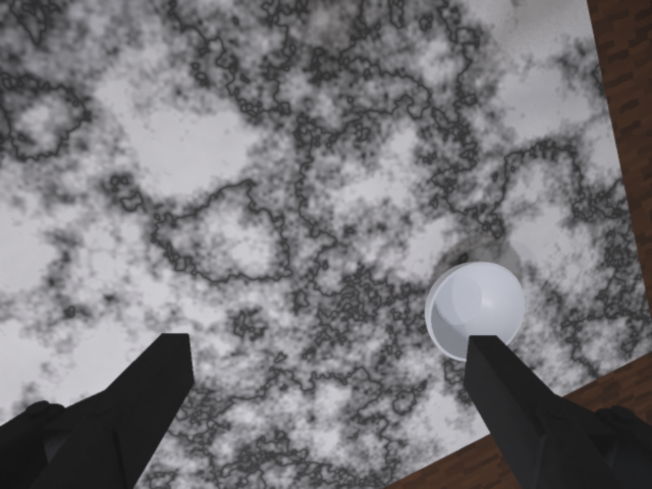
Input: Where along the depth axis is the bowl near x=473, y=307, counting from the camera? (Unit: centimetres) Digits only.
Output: 40.5
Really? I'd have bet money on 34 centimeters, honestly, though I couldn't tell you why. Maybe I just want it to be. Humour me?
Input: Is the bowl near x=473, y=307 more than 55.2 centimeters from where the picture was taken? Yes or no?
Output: No
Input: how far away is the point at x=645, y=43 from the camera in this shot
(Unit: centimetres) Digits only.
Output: 122.8
